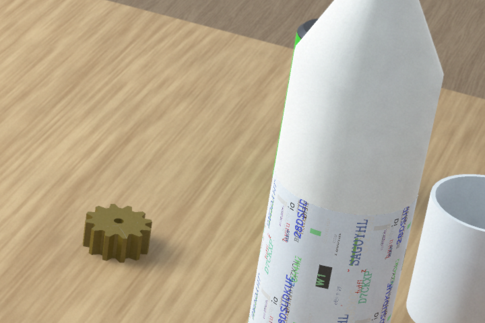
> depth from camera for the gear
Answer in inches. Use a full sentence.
The depth at the gear is 47.9 inches.
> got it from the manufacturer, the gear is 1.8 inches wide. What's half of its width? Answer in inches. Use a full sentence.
That would be 0.9 inches.
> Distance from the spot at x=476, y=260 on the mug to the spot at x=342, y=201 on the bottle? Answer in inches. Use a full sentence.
Between the spot at x=342, y=201 on the bottle and the spot at x=476, y=260 on the mug, the distance is 7.3 inches.
